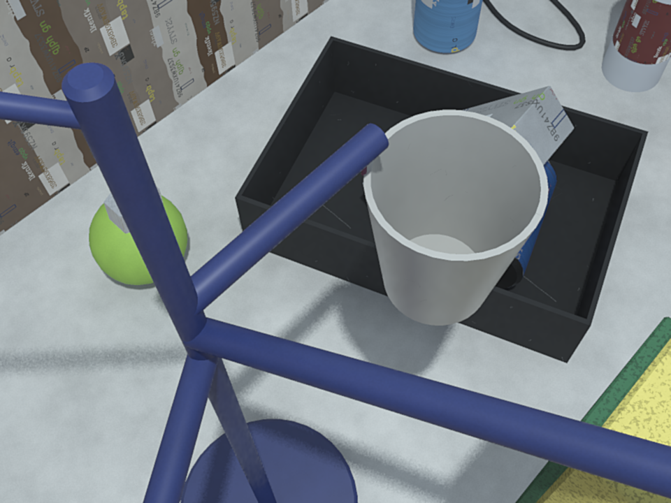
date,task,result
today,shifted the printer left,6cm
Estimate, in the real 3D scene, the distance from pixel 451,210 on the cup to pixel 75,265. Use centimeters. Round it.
Approximately 43cm.
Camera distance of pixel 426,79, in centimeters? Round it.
That's 73cm.
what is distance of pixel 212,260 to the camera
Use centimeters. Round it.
It's roughly 29cm from the lens.
